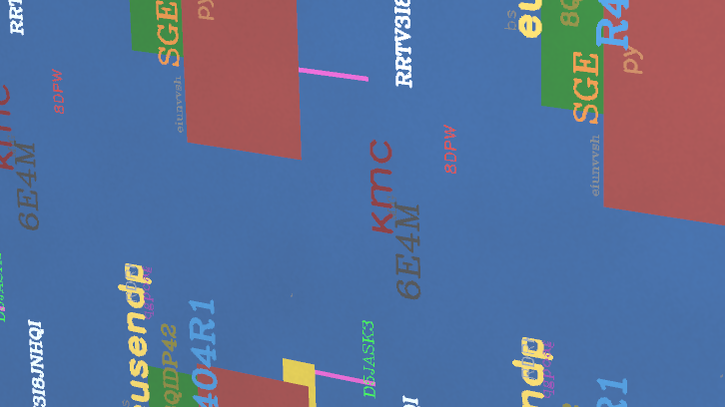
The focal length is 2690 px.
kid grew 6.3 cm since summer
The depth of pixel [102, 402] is 47 cm.
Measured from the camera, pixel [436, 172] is 41.9 cm away.
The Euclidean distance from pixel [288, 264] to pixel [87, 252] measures 4.2 cm.
